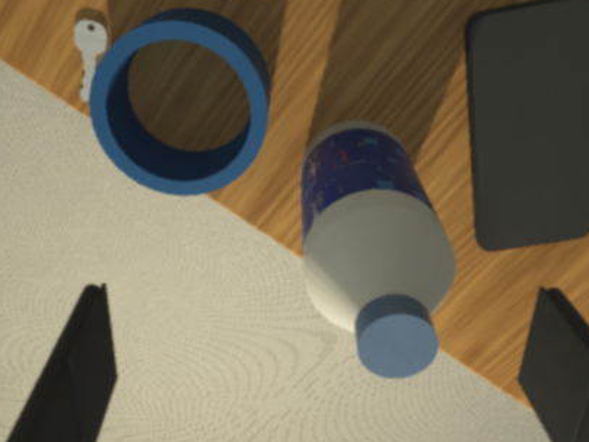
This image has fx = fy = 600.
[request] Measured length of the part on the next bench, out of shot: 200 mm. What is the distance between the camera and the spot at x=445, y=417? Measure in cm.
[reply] The z-distance from the camera to the spot at x=445, y=417 is 134.3 centimeters.
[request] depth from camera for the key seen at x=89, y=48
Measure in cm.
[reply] Relative to the camera, the key seen at x=89, y=48 sits at a depth of 34.1 centimeters.
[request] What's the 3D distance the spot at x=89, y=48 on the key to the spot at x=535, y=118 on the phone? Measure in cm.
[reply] Straight-line distance, the spot at x=89, y=48 on the key to the spot at x=535, y=118 on the phone: 26 centimeters.
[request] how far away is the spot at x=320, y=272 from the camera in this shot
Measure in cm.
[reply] The spot at x=320, y=272 has a depth from the camera of 26.2 centimeters.
